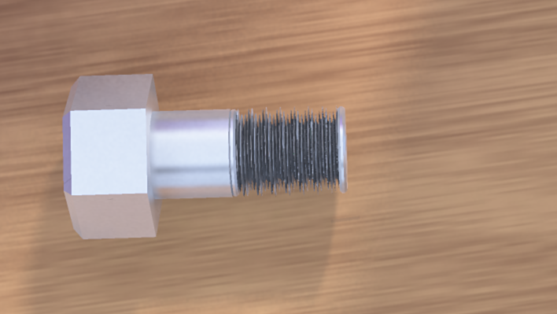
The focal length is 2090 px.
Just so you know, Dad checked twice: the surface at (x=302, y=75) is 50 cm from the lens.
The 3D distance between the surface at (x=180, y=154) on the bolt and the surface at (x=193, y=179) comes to 0.6 cm.
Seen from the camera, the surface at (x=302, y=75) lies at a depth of 50 cm.
